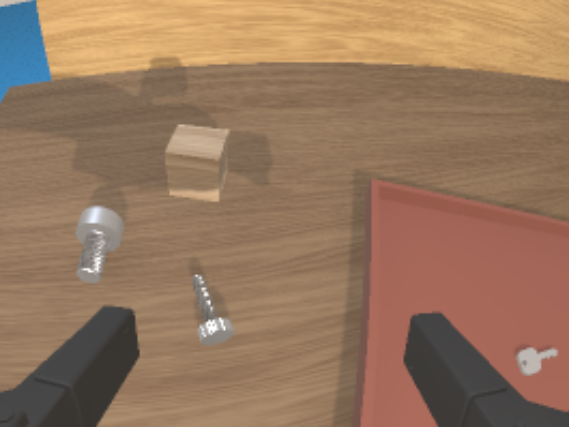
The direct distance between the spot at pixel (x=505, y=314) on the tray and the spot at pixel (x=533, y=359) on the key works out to 4 centimeters.
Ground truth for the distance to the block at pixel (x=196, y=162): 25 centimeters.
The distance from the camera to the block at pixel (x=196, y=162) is 25 centimeters.
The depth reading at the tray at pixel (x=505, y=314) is 23 centimeters.
